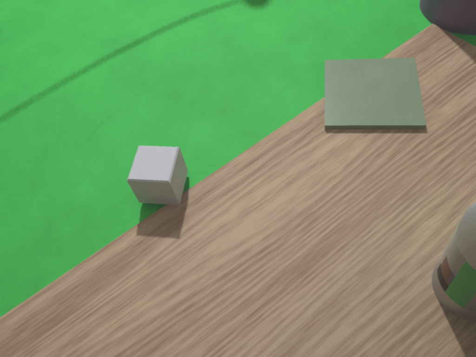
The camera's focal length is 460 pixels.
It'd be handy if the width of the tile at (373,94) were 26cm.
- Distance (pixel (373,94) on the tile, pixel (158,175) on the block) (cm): 19
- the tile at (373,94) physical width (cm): 8
